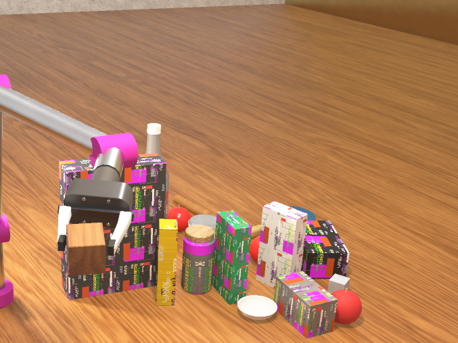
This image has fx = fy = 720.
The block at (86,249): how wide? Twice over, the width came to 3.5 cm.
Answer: 3.5 cm
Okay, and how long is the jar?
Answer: 10.7 cm.
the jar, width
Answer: 4.6 cm wide.
